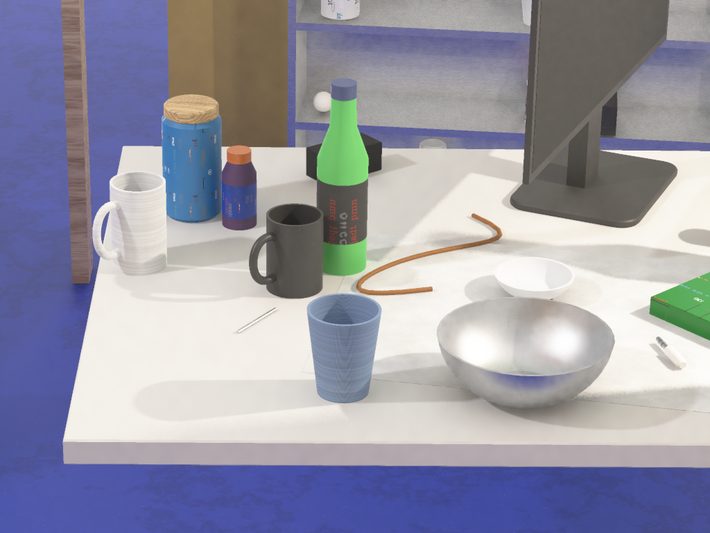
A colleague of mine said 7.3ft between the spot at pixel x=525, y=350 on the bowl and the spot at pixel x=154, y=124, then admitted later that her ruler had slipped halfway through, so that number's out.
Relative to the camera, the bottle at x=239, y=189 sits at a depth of 9.1ft.
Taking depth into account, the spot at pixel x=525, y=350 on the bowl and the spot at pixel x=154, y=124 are 8.6ft apart.
